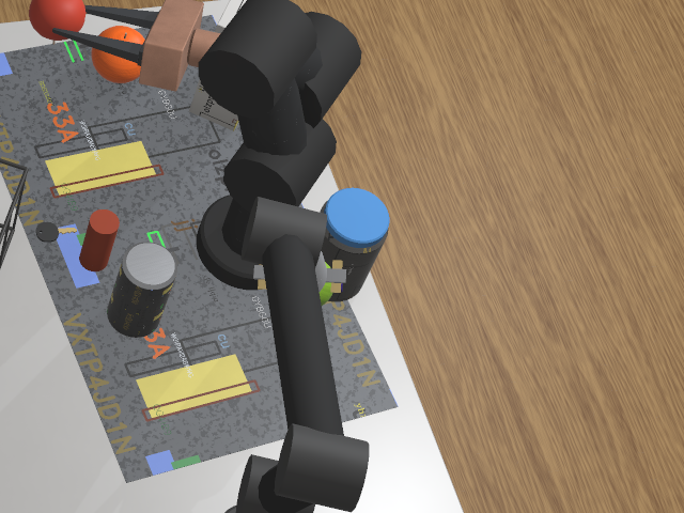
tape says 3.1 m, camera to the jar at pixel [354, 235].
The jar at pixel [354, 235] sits 3.1 m from the camera.
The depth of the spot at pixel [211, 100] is 3.3 m.
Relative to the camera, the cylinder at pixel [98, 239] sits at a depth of 3.1 m.
